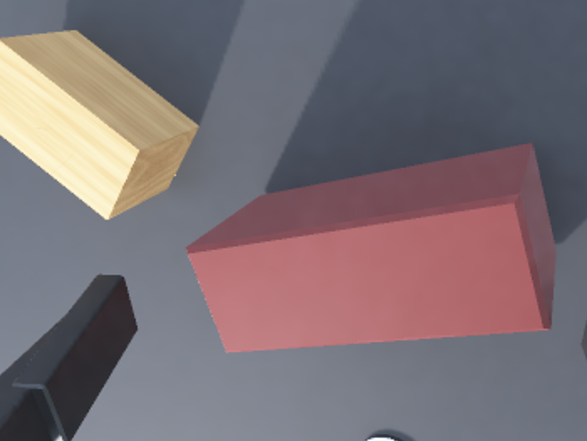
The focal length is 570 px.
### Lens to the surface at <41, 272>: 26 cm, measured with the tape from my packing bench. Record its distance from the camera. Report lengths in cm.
The answer is 26 cm.

